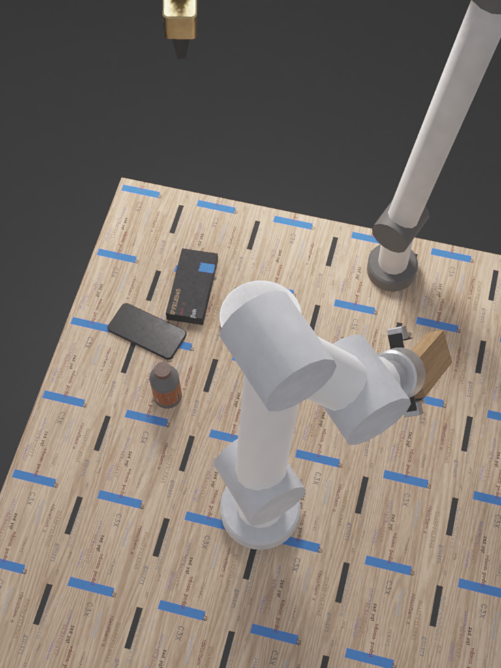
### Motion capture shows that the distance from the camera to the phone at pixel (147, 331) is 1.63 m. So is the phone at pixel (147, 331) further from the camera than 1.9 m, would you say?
nope

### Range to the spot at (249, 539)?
1.45 m

